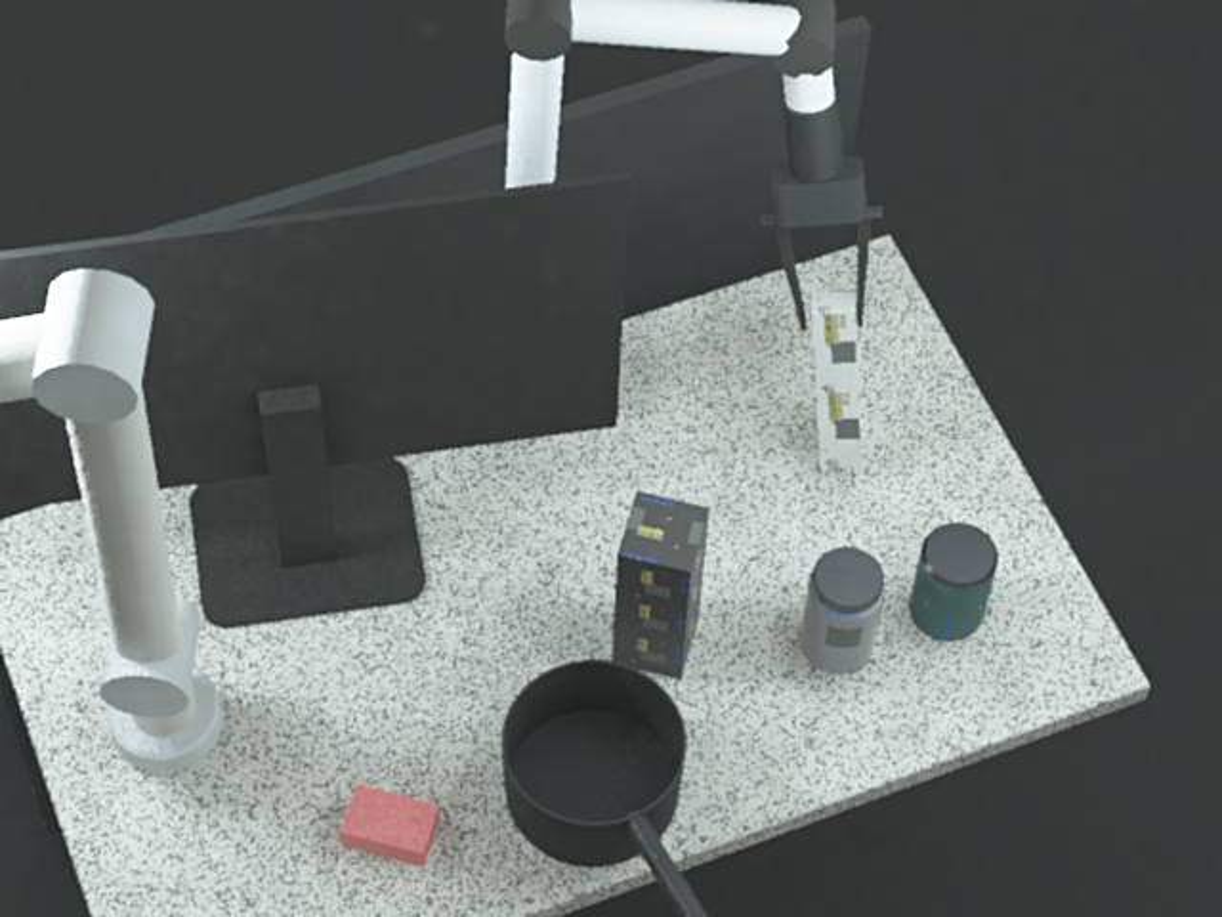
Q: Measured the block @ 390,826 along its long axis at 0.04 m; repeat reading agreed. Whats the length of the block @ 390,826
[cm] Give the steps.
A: Real size = 4.0 cm (your figure)
So the length is 4.0 cm.
